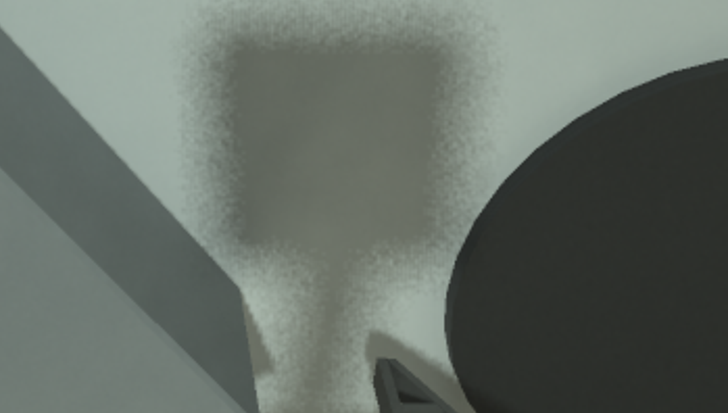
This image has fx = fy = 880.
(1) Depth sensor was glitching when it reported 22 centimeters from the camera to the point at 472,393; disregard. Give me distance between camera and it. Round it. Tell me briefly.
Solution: Somewhere near 18 centimeters.
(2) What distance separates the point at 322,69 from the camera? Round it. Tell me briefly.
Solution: I'd say 14 centimeters.
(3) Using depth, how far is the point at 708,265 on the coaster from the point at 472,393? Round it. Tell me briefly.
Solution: Estimated: 5 centimeters.
